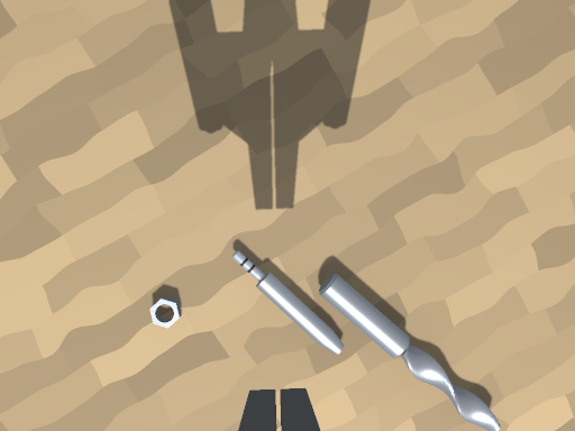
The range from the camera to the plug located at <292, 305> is 17.8 cm.
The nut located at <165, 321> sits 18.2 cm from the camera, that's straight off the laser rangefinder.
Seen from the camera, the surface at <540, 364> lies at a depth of 19.3 cm.
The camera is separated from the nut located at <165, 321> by 18.2 cm.
